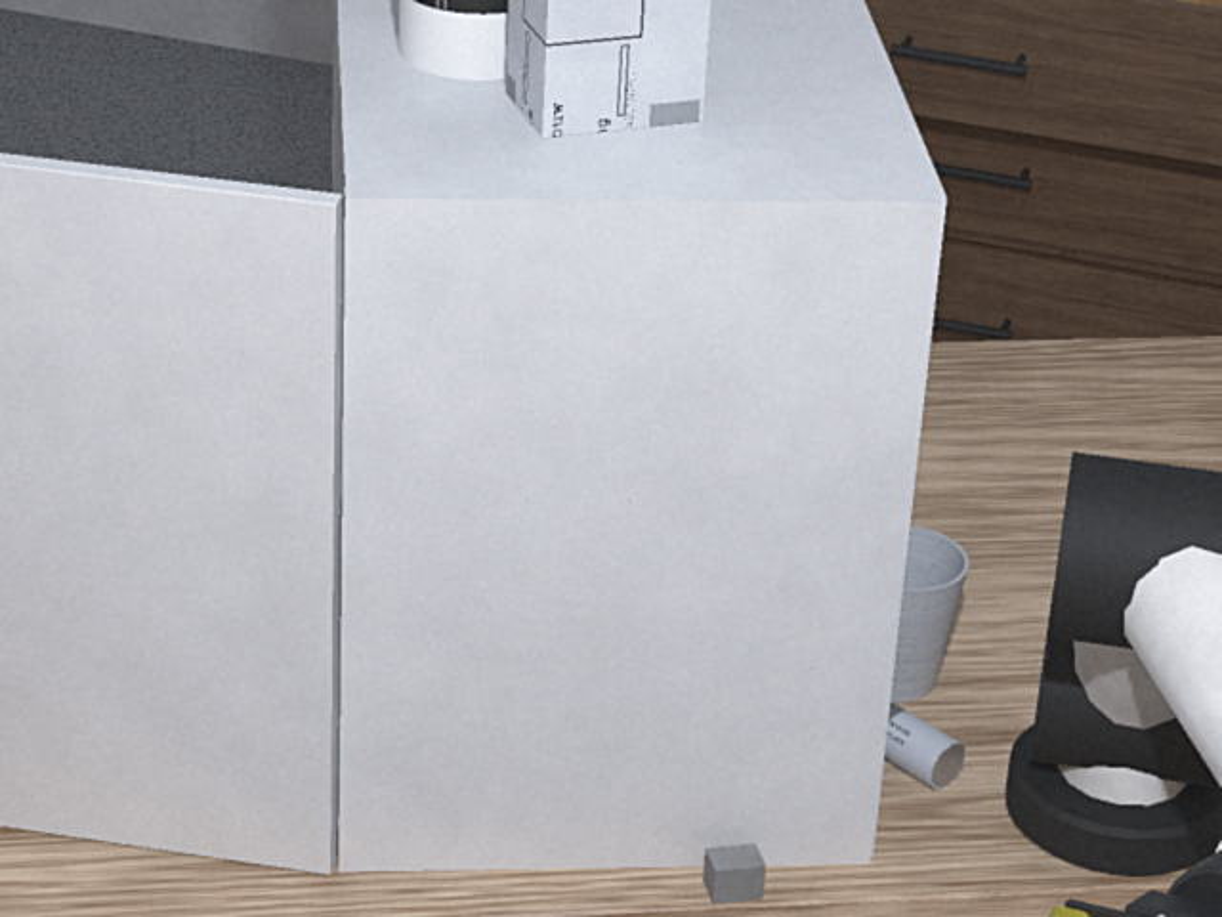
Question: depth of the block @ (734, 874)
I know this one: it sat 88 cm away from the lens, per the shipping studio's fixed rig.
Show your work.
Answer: Depth ≈ 88.0 cm (your figure)
There's nothing to calculate: the depth is 88.0 cm.
